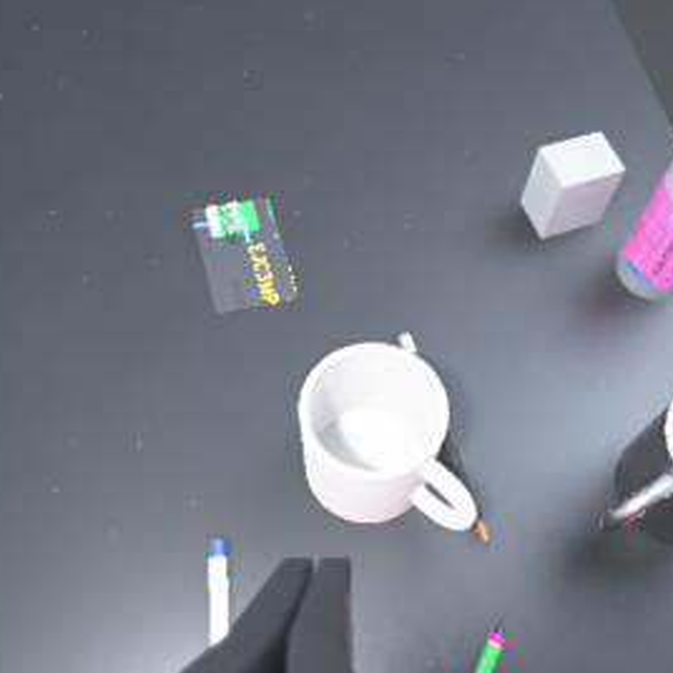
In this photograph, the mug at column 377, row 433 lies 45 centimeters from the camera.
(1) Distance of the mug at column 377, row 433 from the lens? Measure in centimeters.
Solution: That's 45 centimetres.
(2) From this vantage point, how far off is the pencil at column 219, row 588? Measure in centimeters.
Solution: 39.6 centimetres.
